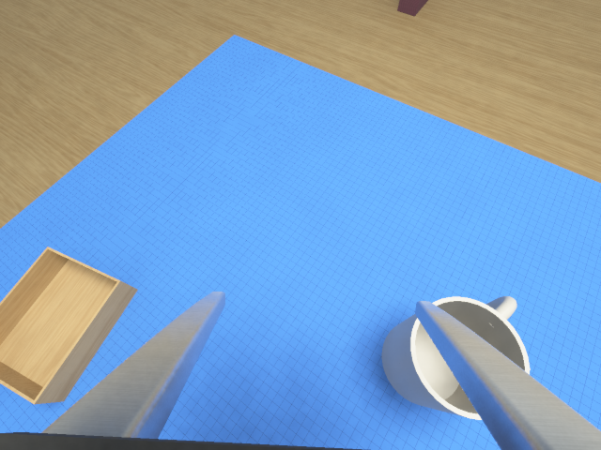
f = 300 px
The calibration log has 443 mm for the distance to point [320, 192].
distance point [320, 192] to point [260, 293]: 167 mm
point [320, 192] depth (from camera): 443 mm
